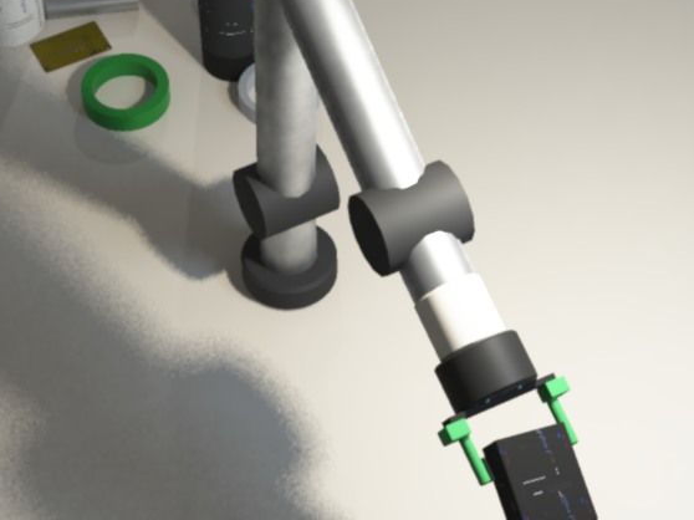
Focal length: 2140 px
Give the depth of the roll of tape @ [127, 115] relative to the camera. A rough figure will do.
2.5 metres

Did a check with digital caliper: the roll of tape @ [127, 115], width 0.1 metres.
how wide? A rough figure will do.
0.1 metres

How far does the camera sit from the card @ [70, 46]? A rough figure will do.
2.5 metres

